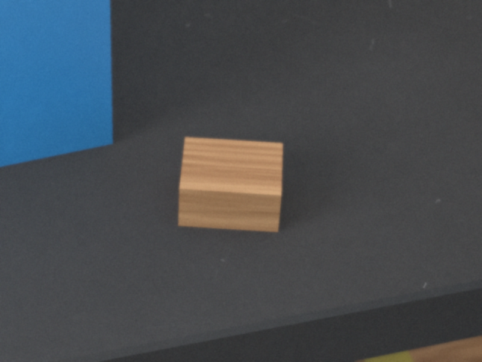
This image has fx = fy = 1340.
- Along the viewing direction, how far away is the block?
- 46.4 centimetres
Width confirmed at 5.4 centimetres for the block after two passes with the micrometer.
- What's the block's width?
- 5.4 centimetres
